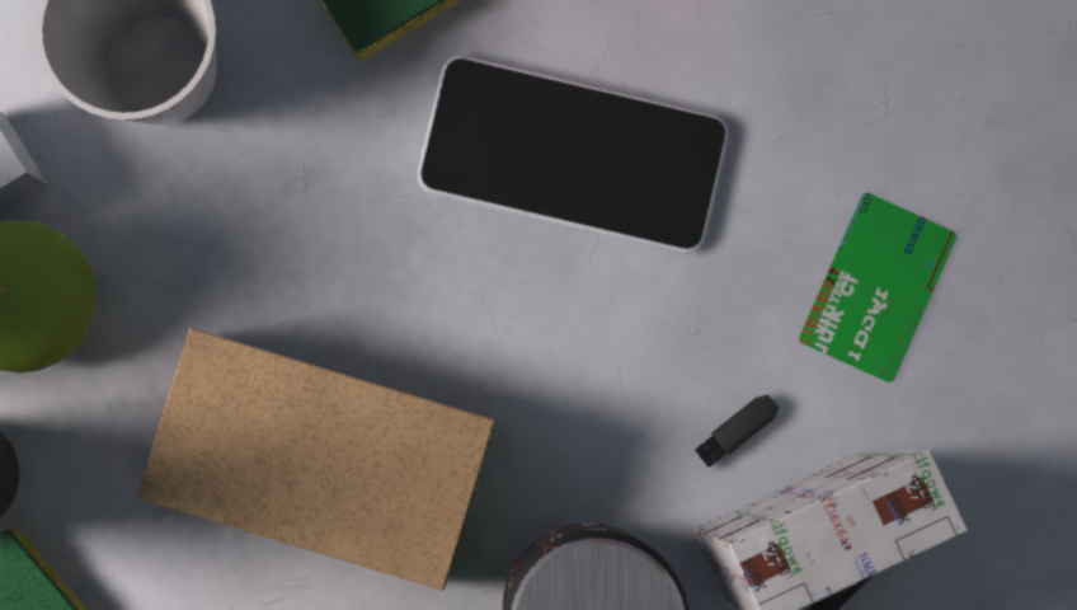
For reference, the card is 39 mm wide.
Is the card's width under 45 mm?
Yep.
